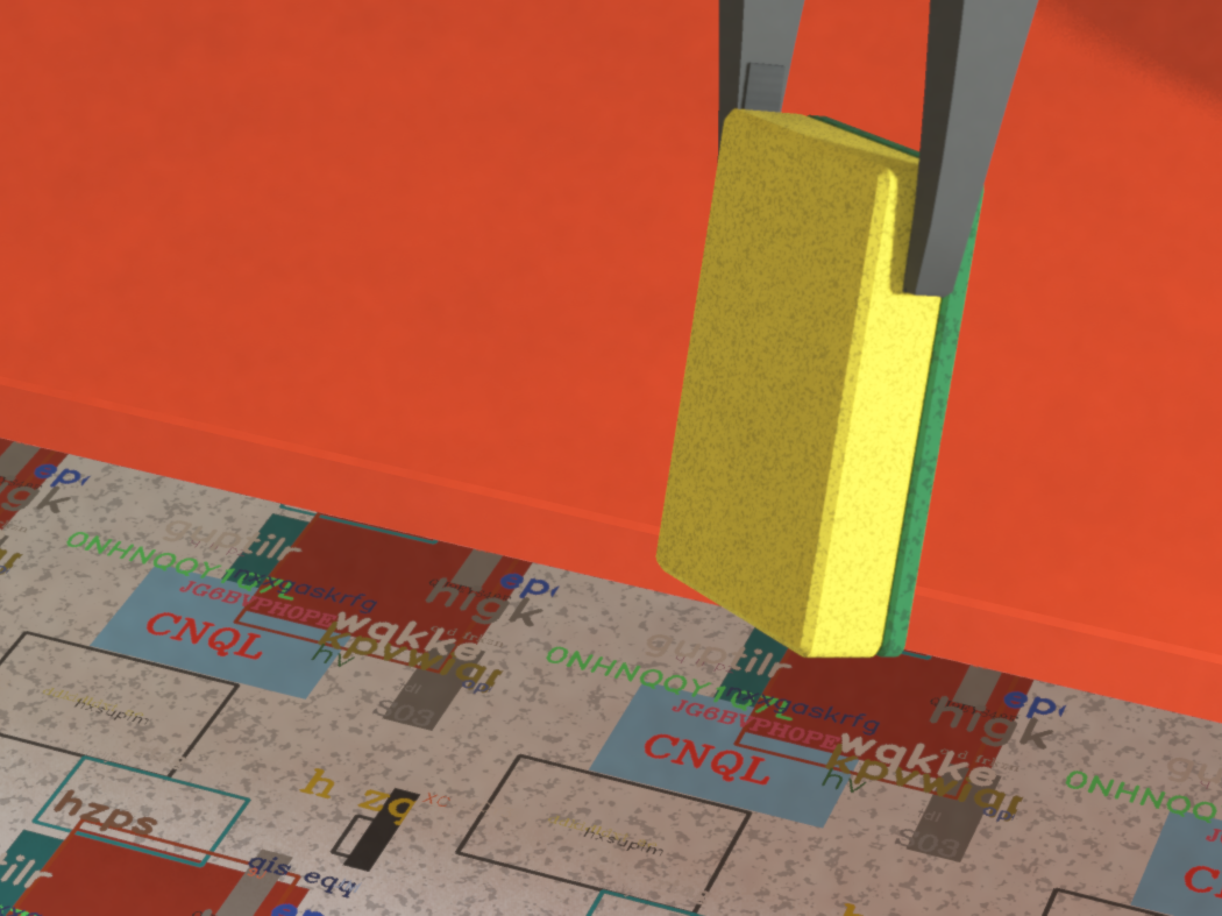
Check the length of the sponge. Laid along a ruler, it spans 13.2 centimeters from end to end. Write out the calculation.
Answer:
Actual span ≈ 13.2 cm (your figure)
There's nothing to calculate: the length is 13.2 cm.
